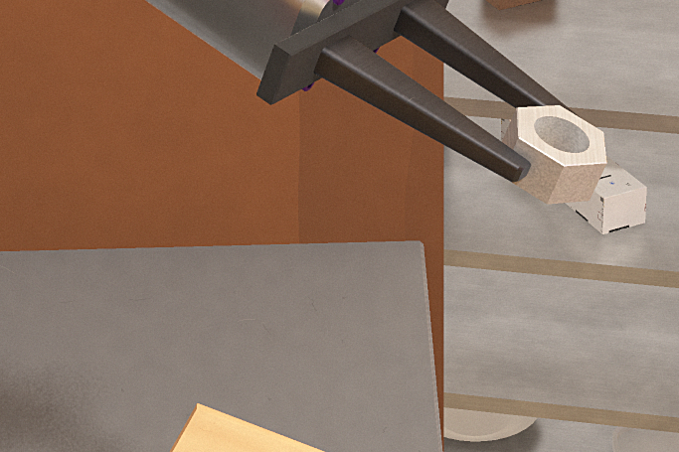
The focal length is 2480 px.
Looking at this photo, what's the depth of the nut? approx. 670 millimeters
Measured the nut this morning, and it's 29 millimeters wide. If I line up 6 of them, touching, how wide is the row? 174 millimeters
